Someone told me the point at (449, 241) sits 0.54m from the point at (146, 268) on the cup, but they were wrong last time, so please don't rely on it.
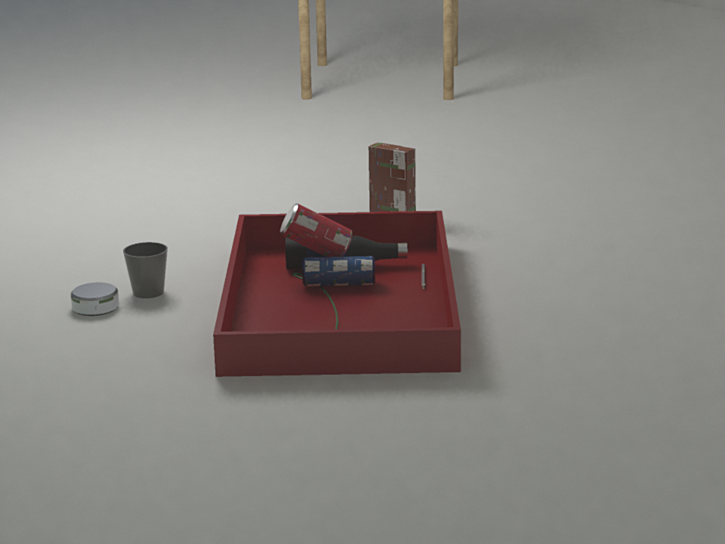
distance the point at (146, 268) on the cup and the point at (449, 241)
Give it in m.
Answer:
0.64m.
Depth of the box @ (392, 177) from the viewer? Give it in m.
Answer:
3.21m.
